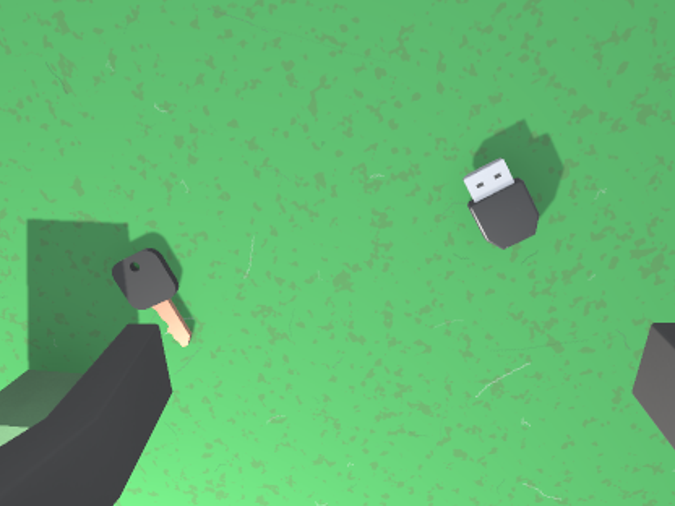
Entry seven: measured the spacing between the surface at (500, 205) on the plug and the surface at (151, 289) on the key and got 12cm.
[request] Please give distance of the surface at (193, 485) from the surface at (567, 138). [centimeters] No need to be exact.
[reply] 19cm
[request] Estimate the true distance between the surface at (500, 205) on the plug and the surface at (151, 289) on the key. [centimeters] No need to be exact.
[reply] That's given as 12cm.
